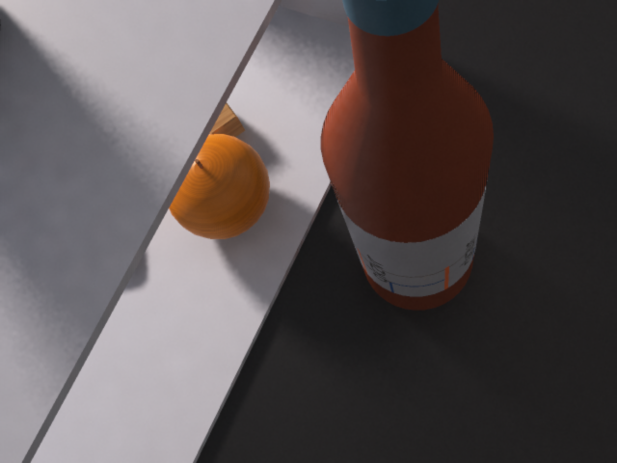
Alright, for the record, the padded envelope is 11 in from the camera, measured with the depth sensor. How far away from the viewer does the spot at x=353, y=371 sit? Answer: It's about 18.1 in away.
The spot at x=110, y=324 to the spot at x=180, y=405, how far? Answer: That's roughly 3.2 in.
